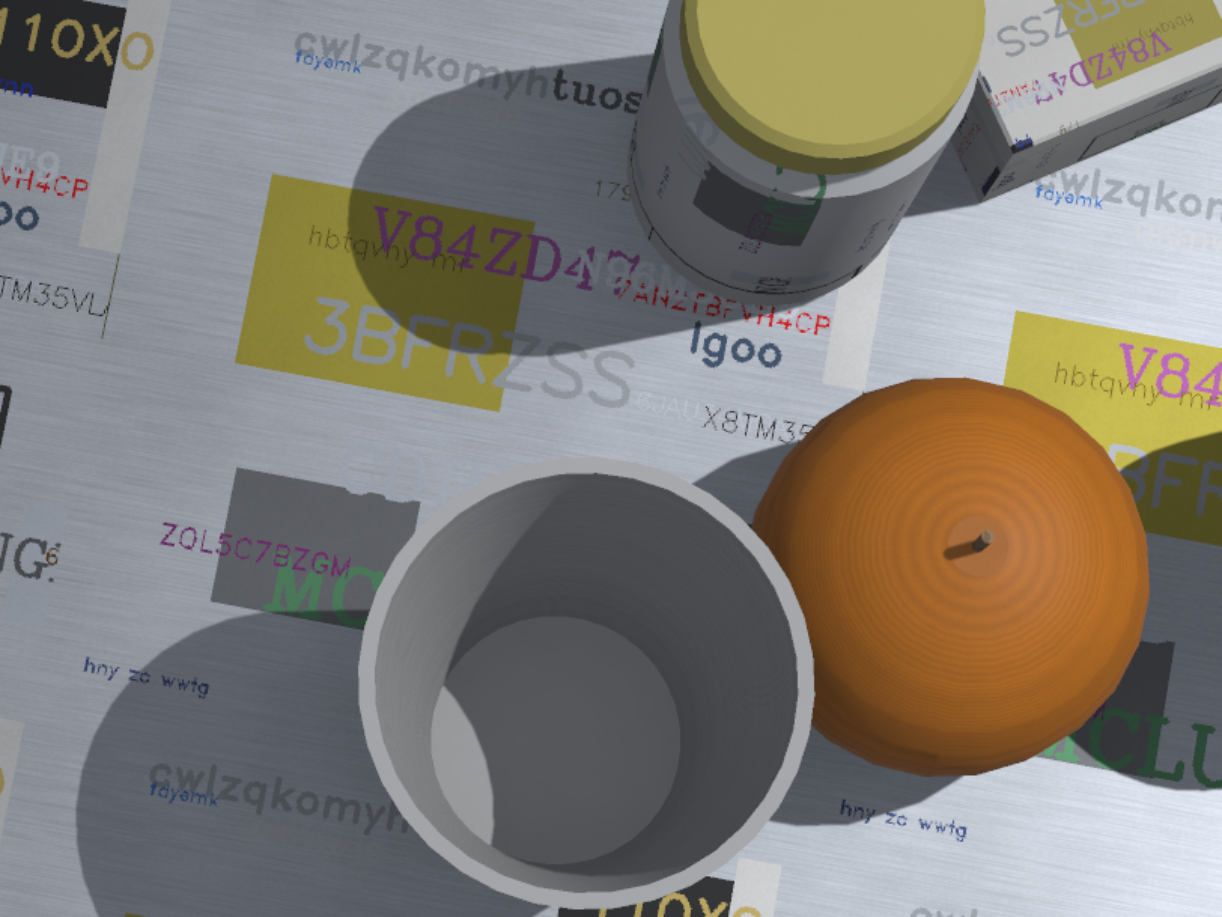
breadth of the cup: 8.3 cm
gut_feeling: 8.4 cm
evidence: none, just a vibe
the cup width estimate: 8.3 cm
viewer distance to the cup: 72.5 cm
